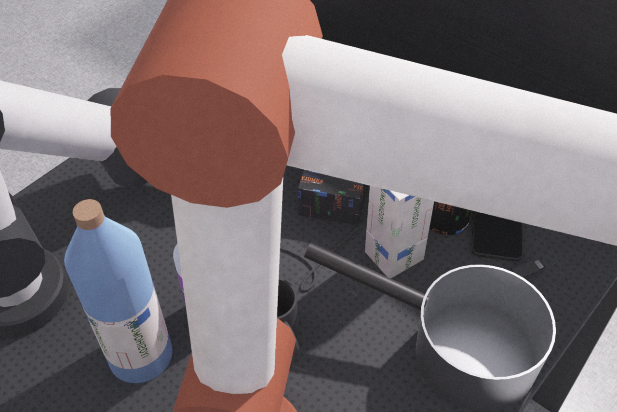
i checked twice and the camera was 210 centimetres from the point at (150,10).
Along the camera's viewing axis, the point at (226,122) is 32.3 centimetres out.
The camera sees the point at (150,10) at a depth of 210 centimetres.
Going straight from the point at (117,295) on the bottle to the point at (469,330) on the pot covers 37.7 centimetres.
